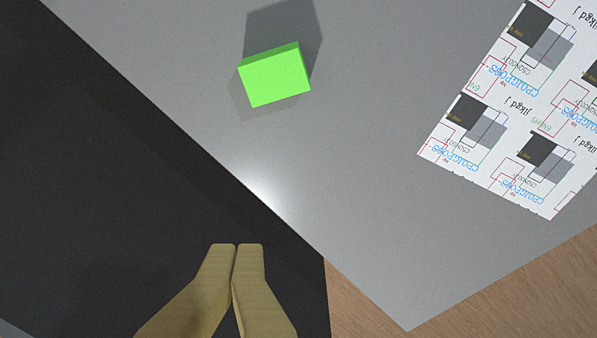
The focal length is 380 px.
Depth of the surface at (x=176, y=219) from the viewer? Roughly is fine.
About 23 inches
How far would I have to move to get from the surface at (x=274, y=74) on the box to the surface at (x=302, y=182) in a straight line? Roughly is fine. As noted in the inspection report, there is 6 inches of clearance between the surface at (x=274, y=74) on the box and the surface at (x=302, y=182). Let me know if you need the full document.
6 inches
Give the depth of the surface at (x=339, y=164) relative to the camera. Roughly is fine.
About 19 inches
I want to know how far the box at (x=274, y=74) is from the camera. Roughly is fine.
About 15 inches
